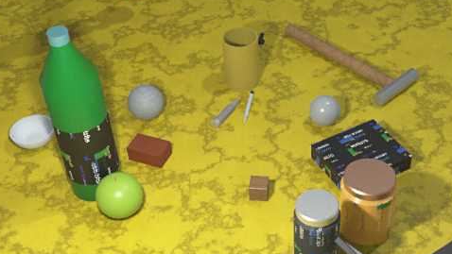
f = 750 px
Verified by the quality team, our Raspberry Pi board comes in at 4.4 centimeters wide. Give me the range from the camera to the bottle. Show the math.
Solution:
Actual size ≈ 8.6 cm
Endpoints: (51, 121), (105, 105)
Apparent size = sqrt((105 - 51)^2 + (121 - 105)^2) = 56 px
Distance = focal length * actual size / apparent size = 750 * 8.6 / 56 = 115.2 cm
